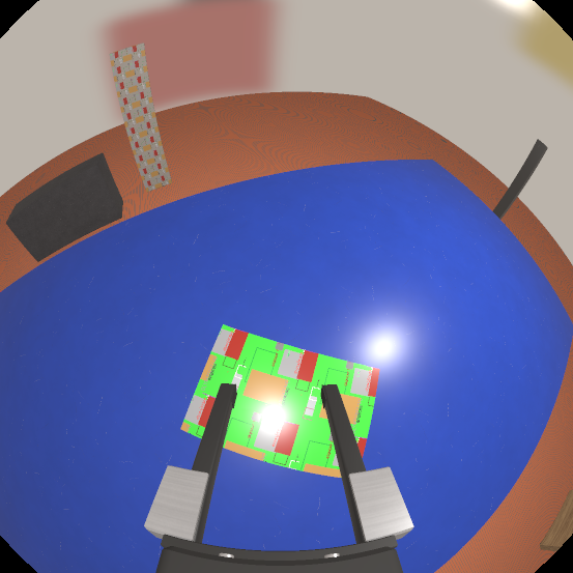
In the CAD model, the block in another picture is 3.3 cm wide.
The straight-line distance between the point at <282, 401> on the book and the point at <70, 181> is 159.6 cm.
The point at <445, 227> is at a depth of 47.4 cm.
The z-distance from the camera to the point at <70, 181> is 87.2 cm.
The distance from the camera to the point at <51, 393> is 21.2 cm.
